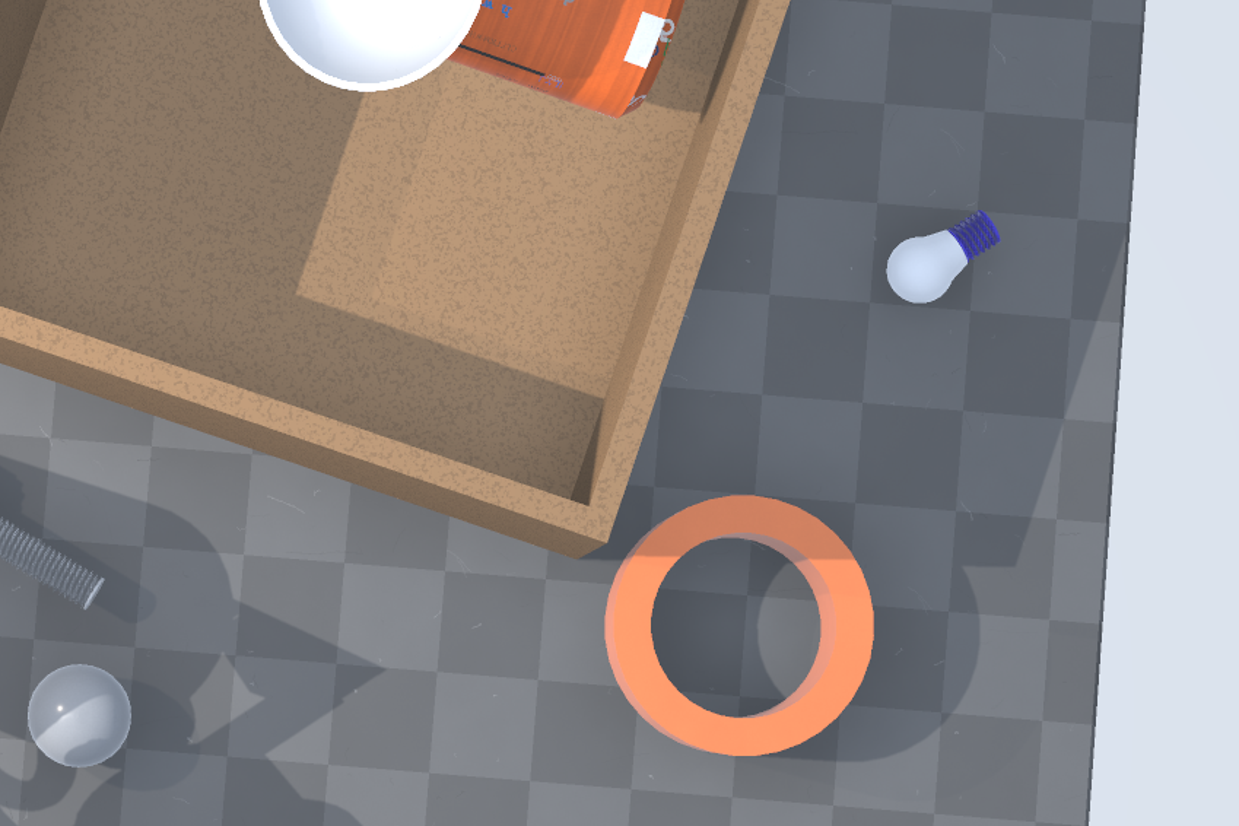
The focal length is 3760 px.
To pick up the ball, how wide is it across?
0.04 metres
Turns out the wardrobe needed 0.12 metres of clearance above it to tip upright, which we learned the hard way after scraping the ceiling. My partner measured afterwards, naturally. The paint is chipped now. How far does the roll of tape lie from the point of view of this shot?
1.54 metres
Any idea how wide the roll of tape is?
0.11 metres
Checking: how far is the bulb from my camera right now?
1.57 metres
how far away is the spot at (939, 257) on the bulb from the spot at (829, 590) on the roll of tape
0.15 metres
